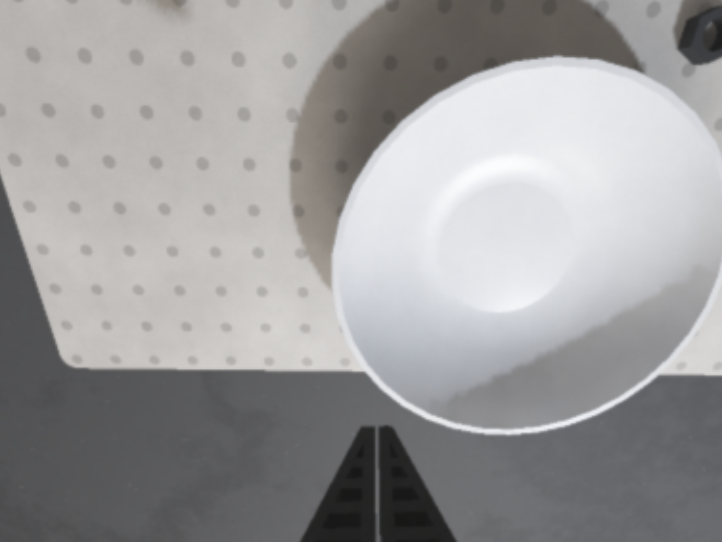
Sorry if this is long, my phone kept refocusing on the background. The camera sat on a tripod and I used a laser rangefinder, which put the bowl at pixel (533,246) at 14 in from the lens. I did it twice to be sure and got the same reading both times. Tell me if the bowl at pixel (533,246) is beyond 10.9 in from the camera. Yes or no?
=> yes
